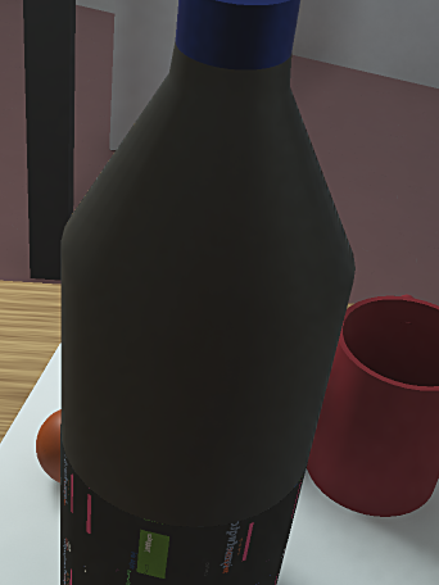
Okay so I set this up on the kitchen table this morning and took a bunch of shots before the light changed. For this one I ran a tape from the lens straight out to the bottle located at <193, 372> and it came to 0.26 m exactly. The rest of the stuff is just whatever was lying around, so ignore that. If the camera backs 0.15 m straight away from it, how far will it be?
0.41 m.
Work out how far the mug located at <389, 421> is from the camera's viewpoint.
0.47 m.
